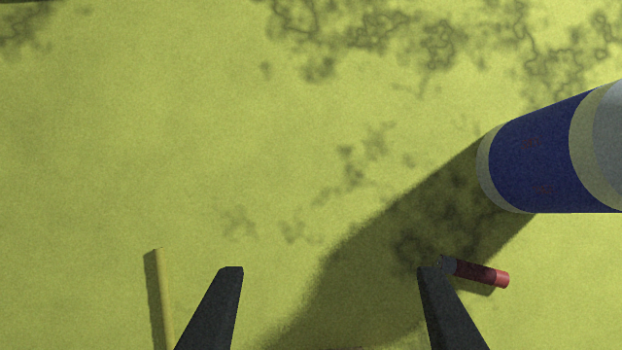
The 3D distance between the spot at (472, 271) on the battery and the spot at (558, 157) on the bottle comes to 9 centimetres.
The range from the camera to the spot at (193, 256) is 24 centimetres.
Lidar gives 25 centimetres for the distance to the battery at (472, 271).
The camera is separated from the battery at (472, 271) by 25 centimetres.
